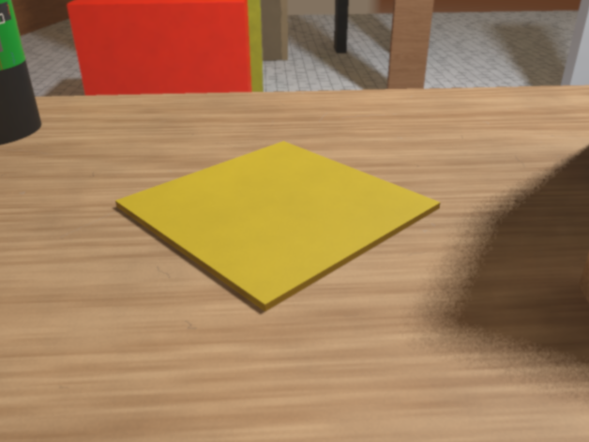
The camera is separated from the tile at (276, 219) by 22.5 cm.
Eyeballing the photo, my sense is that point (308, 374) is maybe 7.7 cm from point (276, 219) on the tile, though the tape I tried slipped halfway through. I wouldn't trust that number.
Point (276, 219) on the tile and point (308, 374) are 8.5 cm apart.
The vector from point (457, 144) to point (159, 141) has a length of 16.8 cm.
